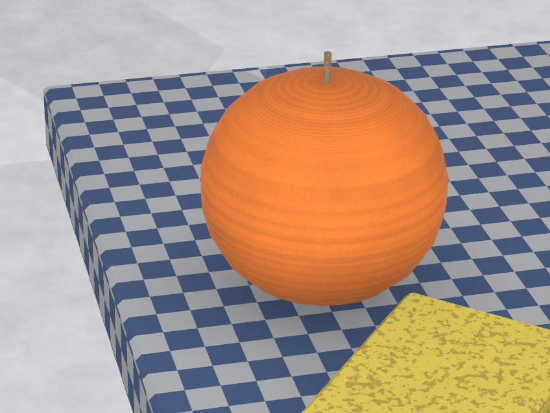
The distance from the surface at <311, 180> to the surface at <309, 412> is 8.9 cm.
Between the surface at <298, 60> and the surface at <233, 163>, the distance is 200.3 cm.
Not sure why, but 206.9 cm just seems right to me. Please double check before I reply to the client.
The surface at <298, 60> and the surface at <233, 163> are 200.3 cm apart.
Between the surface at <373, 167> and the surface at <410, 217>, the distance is 2.2 cm.
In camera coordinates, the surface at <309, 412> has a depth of 52.8 cm.
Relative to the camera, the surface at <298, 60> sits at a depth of 259.3 cm.
